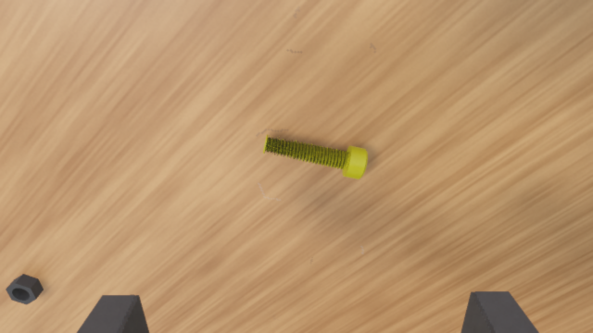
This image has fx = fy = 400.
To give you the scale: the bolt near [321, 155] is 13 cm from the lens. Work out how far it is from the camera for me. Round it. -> 13 cm
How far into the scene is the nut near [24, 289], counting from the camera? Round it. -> 16 cm
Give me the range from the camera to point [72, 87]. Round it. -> 13 cm
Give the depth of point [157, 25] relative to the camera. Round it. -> 12 cm
